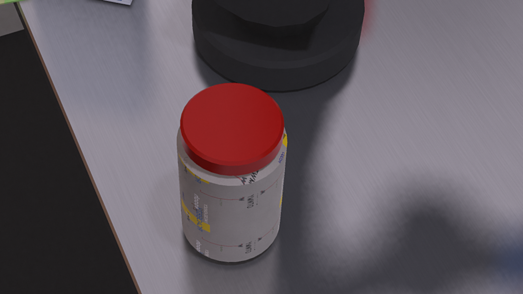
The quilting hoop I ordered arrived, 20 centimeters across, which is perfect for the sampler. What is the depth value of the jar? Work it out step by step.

Actual span ≈ 6.9 cm
Opposite edges: (178, 172), (284, 172)
Span in pixels = 284 - 178 = 106 px
Focal length ≈ 980 px
Depth = focal length × actual span / span in pixels = 980 × 6.9 / 106 = 63.8 cm
